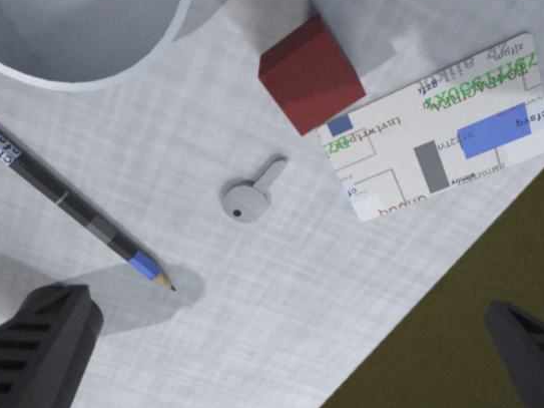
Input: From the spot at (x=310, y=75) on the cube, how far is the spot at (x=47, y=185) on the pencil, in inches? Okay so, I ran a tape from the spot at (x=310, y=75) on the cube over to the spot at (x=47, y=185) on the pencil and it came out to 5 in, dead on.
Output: 5
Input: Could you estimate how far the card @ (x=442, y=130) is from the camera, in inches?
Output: 7.7
